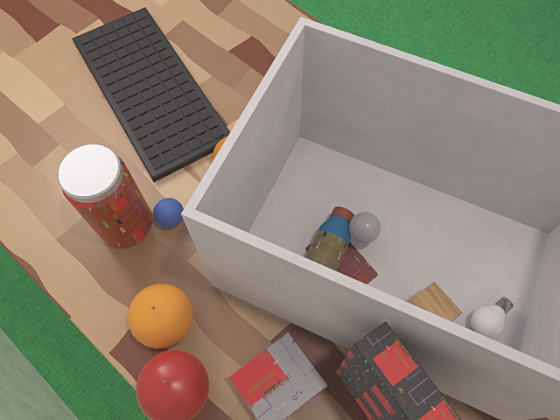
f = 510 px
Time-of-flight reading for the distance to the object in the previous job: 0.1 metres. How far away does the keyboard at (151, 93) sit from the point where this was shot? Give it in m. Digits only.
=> 0.765
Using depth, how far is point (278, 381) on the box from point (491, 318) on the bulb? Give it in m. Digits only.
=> 0.257
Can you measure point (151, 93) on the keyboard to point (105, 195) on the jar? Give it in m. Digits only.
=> 0.263
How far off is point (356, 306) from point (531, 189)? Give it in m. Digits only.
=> 0.303
